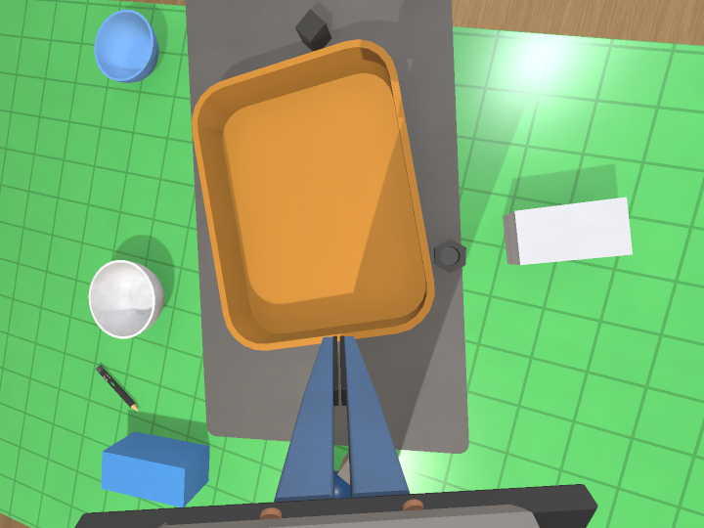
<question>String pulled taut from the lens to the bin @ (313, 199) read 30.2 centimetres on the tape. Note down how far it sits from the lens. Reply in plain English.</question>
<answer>30.2 centimetres.</answer>
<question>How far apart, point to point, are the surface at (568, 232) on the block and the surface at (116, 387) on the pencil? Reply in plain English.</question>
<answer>Straight line: 44.8 centimetres.</answer>
